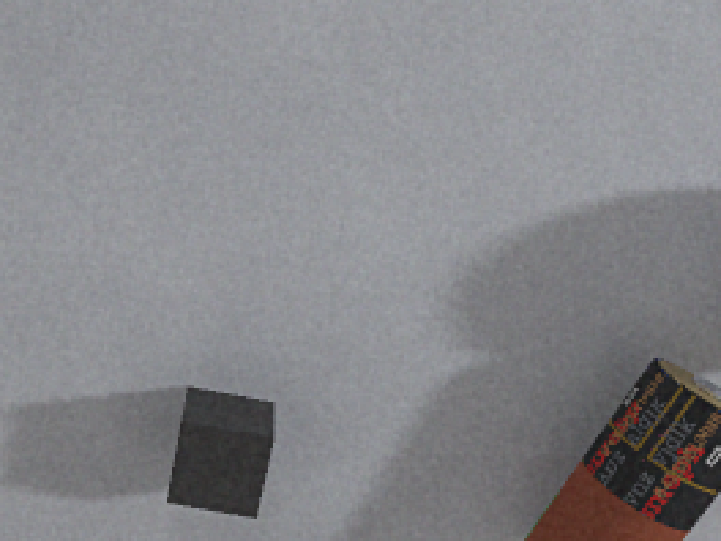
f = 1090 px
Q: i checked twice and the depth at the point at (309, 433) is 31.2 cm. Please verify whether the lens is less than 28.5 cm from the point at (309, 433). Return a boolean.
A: False
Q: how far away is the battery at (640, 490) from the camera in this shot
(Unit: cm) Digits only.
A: 28.8
